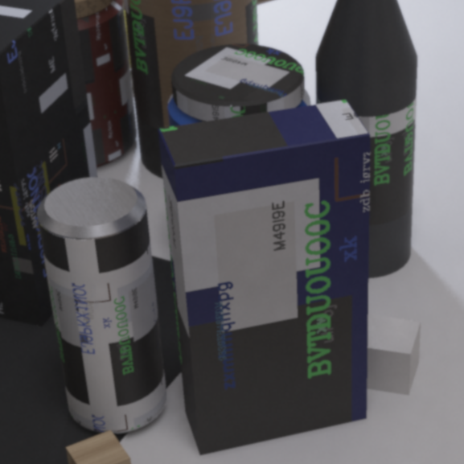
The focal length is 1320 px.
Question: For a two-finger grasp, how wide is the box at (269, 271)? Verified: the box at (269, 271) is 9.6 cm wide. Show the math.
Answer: True size = 9.6 cm (your figure)
No estimate is needed, so the answer is 9.6 cm.
